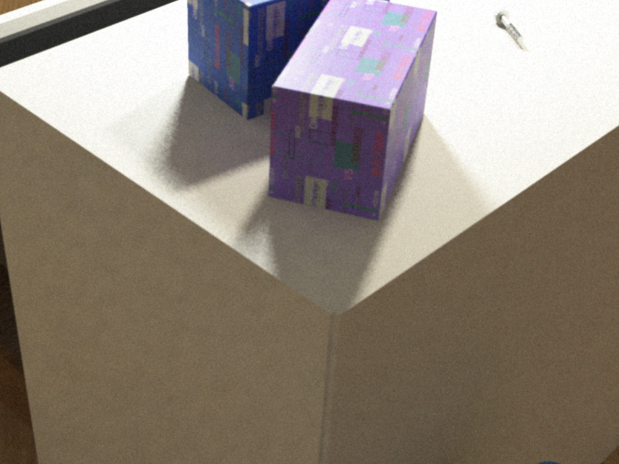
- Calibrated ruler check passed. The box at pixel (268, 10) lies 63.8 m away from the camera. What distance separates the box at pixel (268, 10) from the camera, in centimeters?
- 63.8 m can't be right. It looks like about 63.8 cm.
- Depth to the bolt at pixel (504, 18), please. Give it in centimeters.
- approximately 78.8 cm
